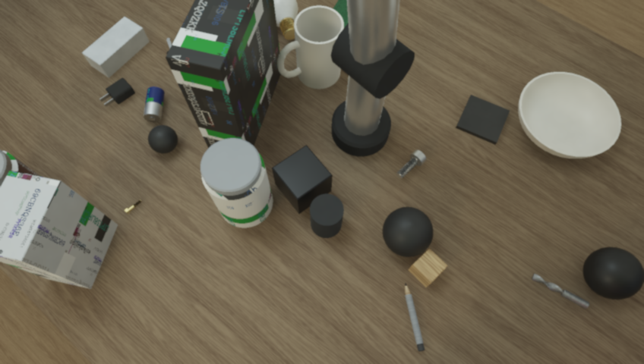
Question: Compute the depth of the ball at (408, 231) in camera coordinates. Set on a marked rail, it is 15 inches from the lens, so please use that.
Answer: 15 inches

